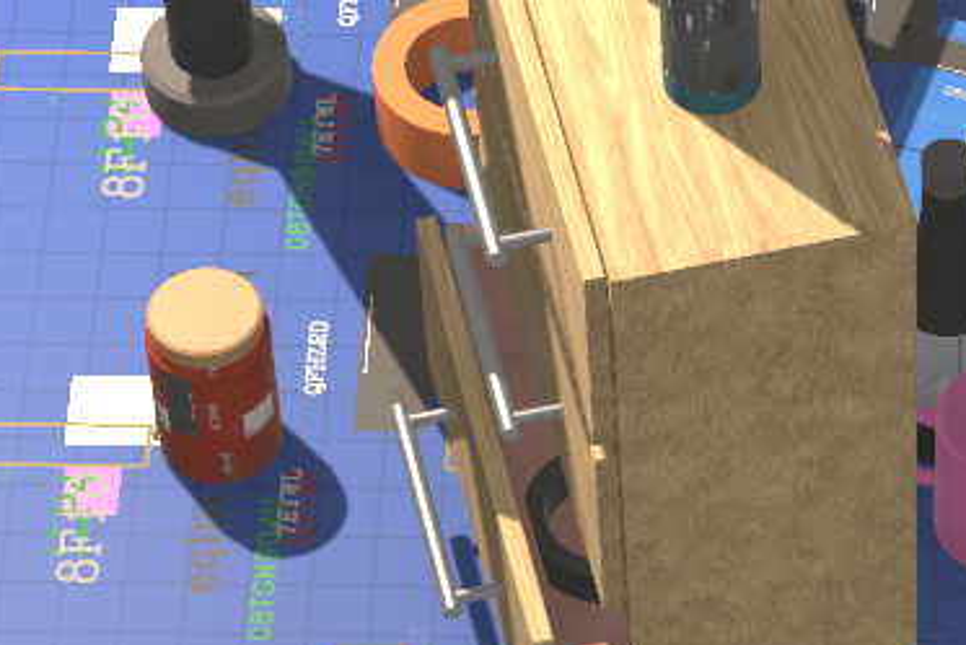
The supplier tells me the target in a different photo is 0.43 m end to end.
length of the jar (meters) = 0.12
